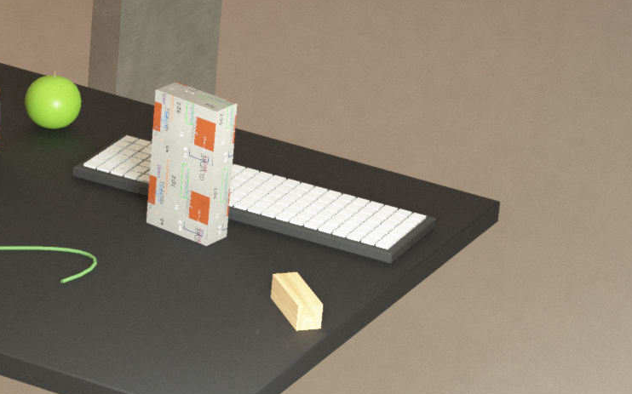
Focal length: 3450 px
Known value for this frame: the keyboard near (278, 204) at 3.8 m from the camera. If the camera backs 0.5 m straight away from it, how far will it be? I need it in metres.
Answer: 4.3 m
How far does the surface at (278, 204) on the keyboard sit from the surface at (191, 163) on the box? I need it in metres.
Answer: 0.14 m
